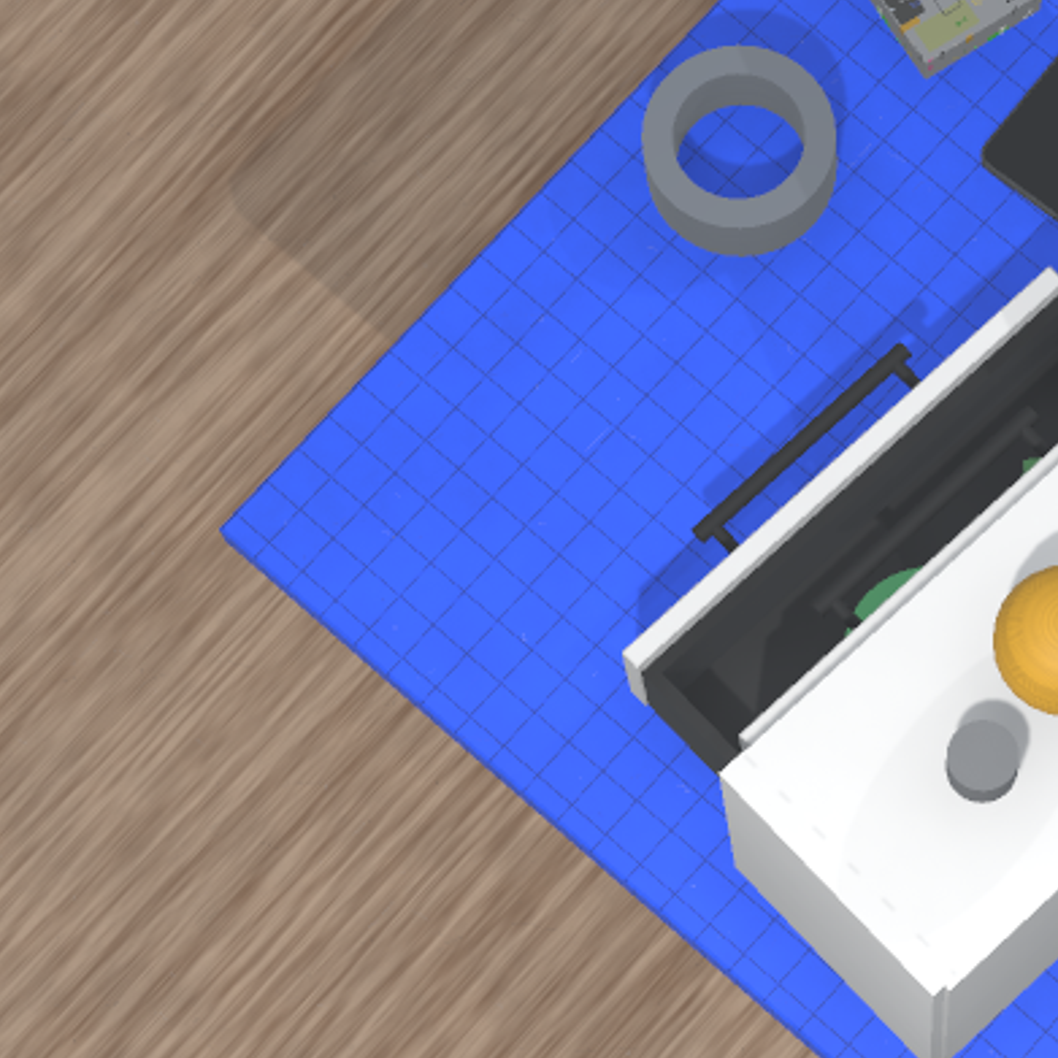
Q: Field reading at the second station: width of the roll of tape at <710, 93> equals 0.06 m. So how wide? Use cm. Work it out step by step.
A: True span ~ 6.0 cm (from the question)
Answer: 6.0 cm
